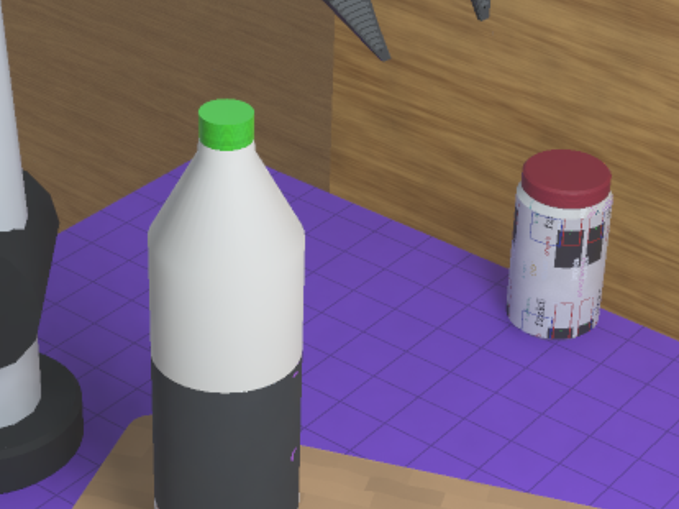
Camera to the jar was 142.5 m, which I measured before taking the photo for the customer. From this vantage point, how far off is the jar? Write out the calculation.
142.5 m can't be right, so I'll go by the picture.
True span ≈ 13.8 cm
Edges: (548, 338), (569, 151)
Span in the image = √((569 − 548)² + (338 − 151)²) = 188 px
Focal length ≈ 1960 px
Distance = focal length × true span / span in the image = 1960 × 13.8 / 188 = 143.9 cm
